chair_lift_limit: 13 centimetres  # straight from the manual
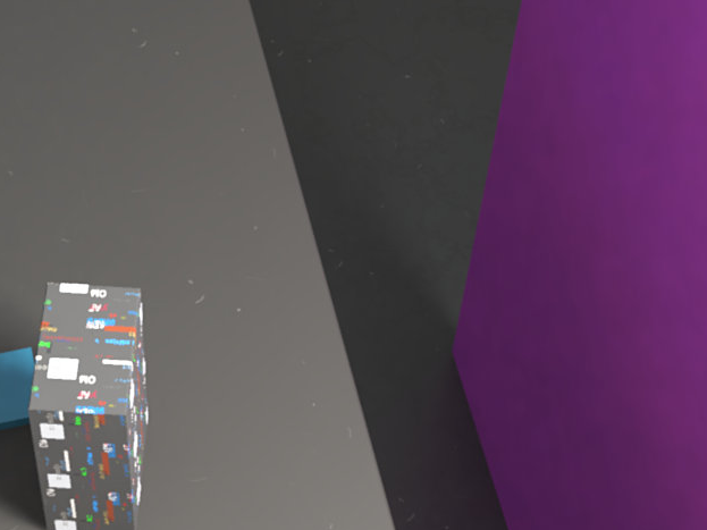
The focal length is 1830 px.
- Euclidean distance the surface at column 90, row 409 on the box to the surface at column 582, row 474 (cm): 78.3
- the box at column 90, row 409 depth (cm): 114.1
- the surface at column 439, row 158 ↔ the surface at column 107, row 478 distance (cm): 129.8
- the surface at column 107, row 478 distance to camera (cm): 120.9
